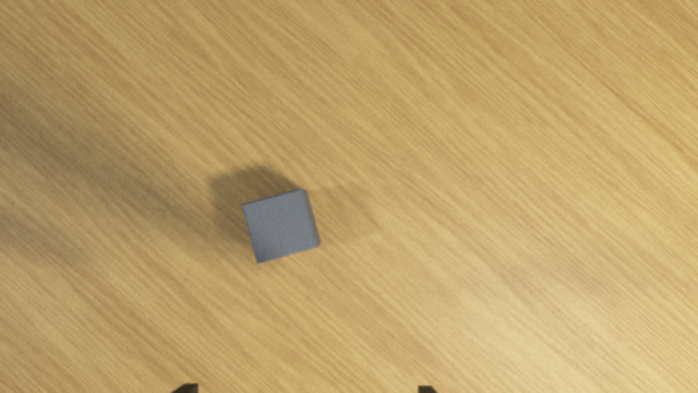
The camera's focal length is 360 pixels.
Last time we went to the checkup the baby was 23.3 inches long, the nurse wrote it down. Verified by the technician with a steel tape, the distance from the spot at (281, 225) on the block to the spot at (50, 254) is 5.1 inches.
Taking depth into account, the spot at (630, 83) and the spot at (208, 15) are 9.1 inches apart.
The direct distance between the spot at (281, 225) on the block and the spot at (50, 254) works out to 5.1 inches.
